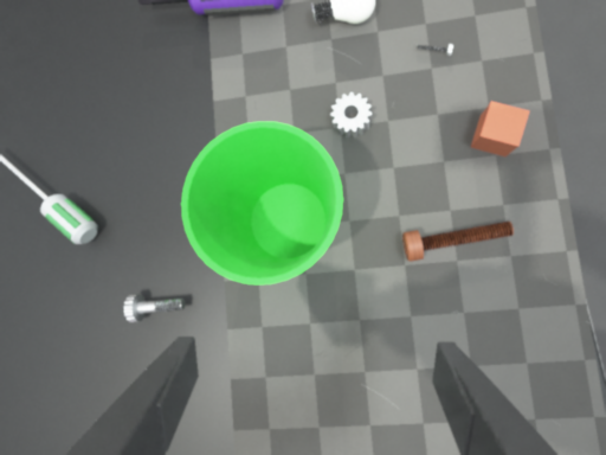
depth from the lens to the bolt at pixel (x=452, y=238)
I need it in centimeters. 25.1 centimetres
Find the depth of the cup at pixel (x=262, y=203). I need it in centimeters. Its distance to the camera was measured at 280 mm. 28 centimetres
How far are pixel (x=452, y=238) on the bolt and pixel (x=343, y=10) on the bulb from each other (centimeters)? 16.7 centimetres
